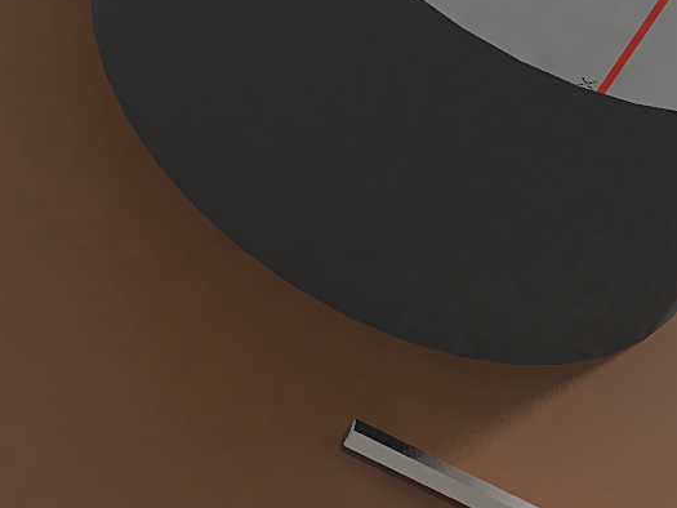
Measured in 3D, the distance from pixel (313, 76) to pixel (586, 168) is 3 cm.
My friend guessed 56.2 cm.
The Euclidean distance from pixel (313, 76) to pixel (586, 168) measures 3 cm.
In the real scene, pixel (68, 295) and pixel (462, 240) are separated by 4.2 cm, point to point.
